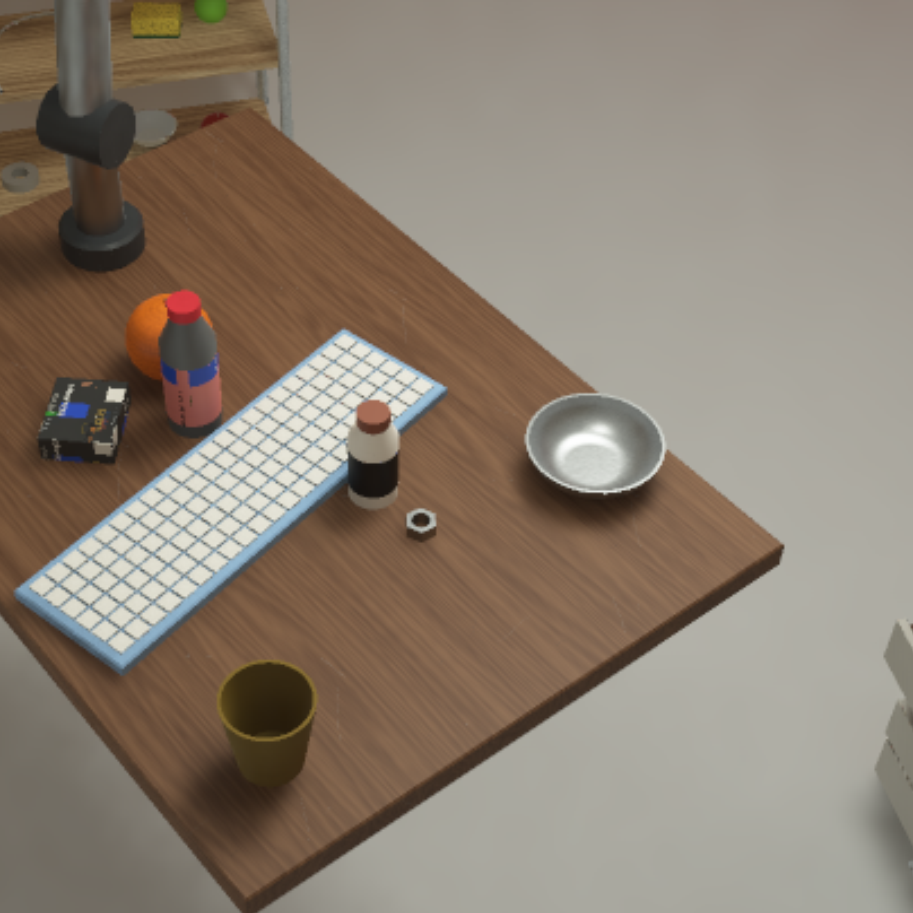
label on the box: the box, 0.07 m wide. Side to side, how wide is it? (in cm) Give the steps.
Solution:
Actual span = 7.0 cm (given)
There's nothing to calculate: the width is 7.0 cm.
